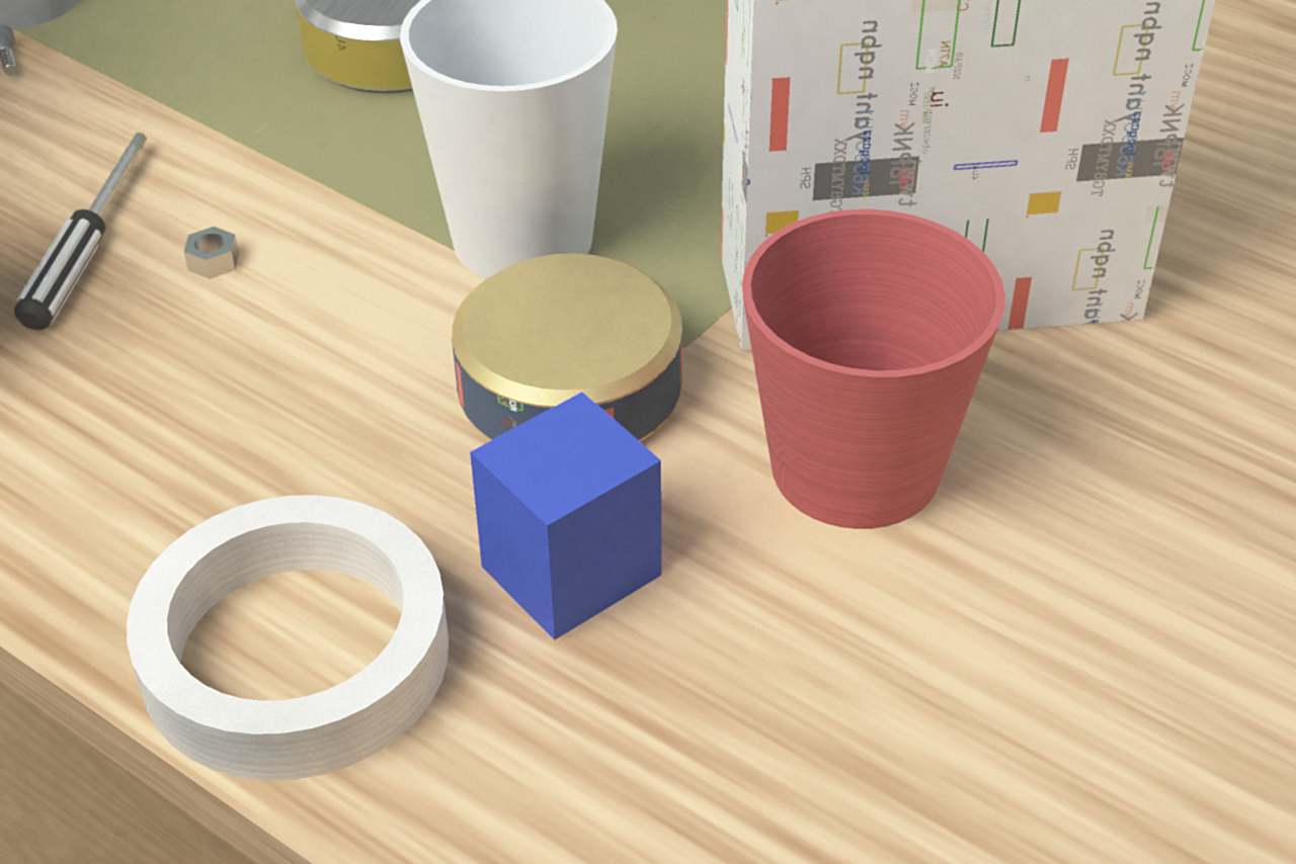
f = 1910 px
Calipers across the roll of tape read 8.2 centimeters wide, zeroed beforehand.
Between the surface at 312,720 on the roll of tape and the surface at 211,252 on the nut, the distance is 21.4 centimeters.
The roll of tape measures 8.2 centimeters across.
